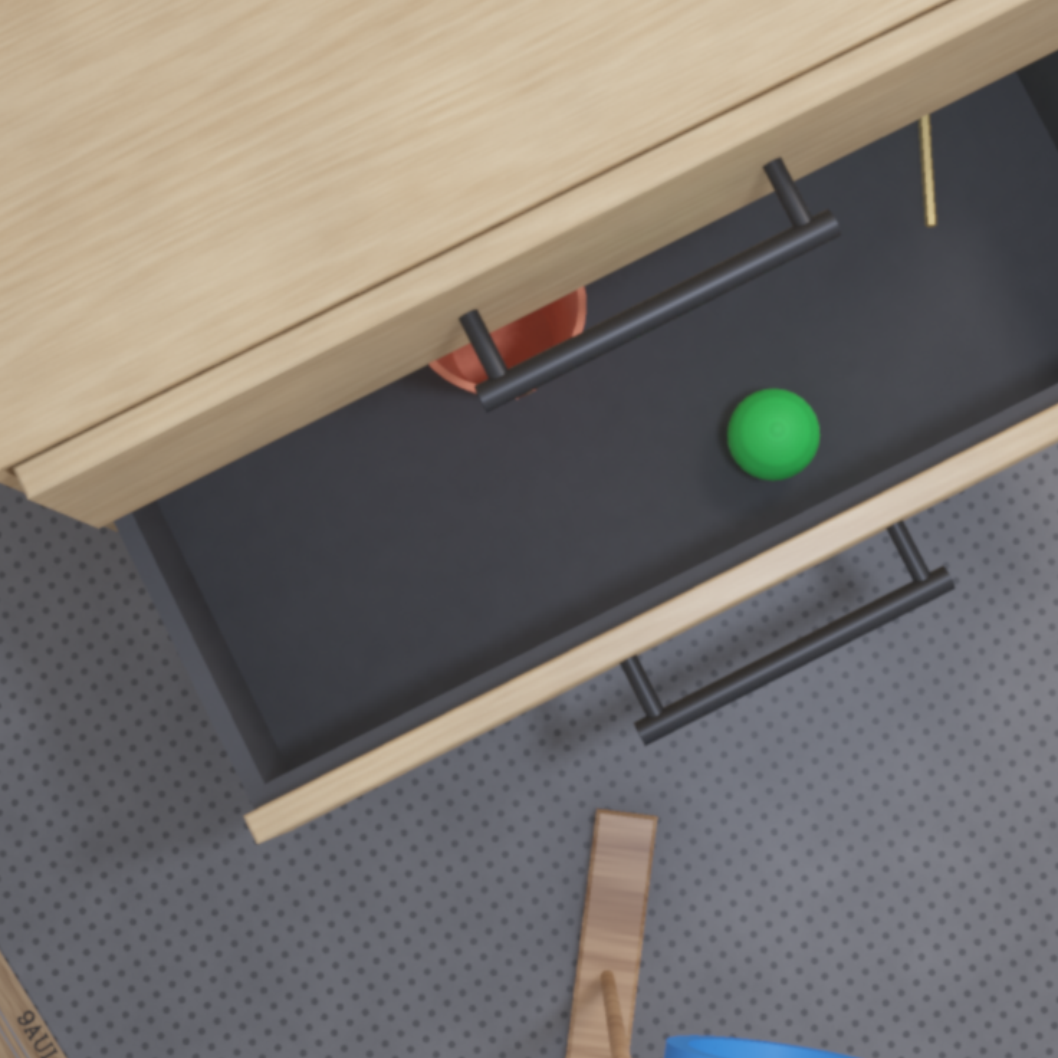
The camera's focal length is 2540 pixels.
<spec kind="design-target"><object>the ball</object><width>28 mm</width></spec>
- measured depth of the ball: 1080 mm
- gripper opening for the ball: 39 mm
